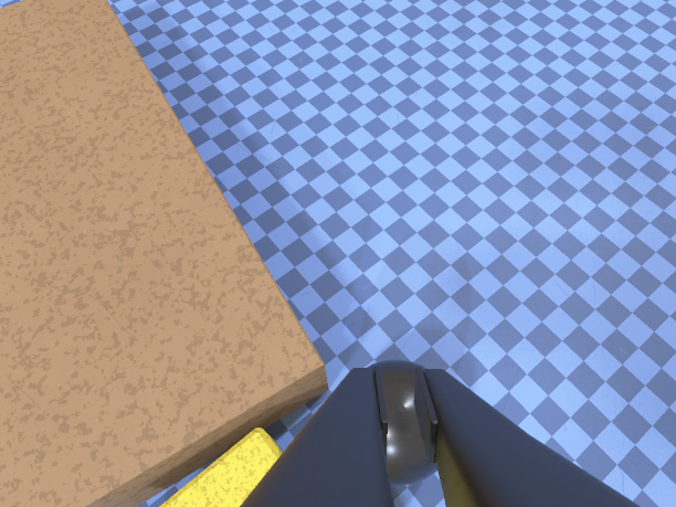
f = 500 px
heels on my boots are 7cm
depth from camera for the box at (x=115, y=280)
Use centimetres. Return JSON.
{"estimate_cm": 19.1}
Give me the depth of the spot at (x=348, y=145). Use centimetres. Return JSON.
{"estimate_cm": 27.3}
